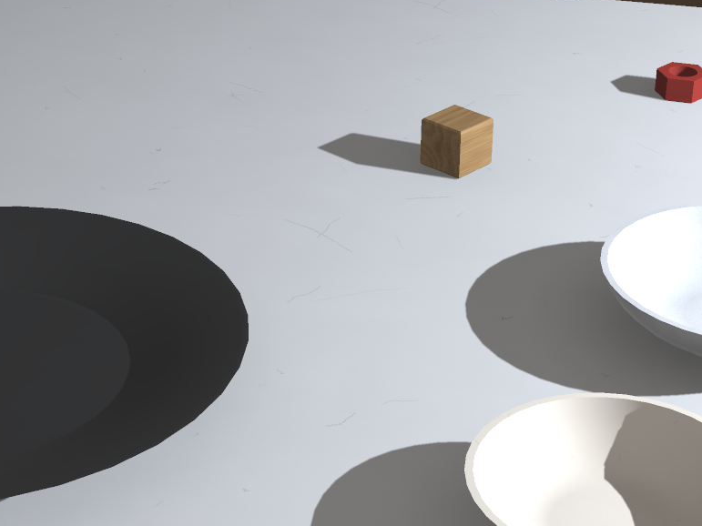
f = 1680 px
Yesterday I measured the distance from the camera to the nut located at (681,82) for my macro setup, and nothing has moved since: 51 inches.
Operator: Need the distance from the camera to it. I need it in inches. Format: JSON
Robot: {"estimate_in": 51}
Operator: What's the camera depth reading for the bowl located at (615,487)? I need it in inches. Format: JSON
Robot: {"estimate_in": 33.5}
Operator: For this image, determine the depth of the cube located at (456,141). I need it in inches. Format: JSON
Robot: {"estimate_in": 45.9}
